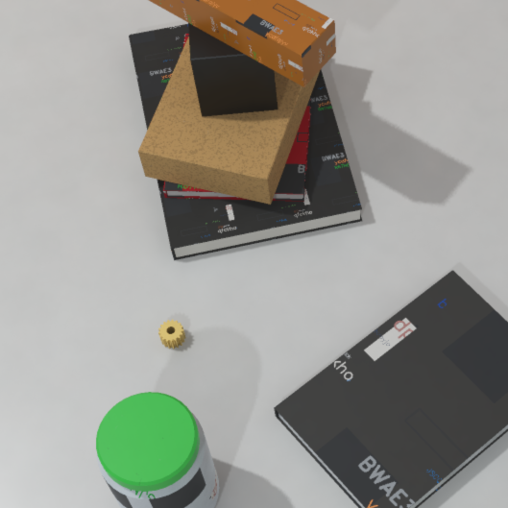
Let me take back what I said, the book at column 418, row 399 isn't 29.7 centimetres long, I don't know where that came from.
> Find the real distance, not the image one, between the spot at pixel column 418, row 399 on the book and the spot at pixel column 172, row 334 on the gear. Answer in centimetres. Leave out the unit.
21.2
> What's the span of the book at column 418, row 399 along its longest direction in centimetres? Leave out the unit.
19.8
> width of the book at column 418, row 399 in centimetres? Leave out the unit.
13.5
